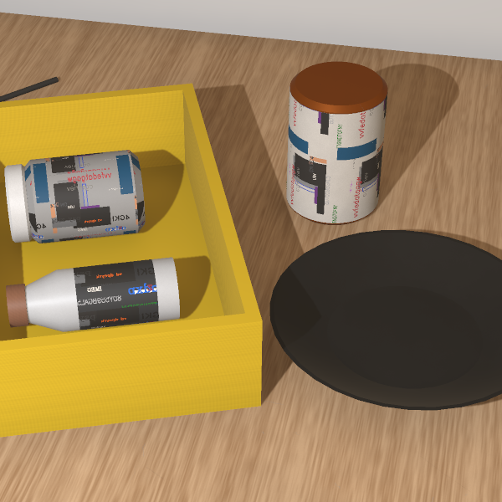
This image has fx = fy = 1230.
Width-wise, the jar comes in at 2.5 in.
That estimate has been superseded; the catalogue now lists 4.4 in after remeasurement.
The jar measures 4.4 in across.
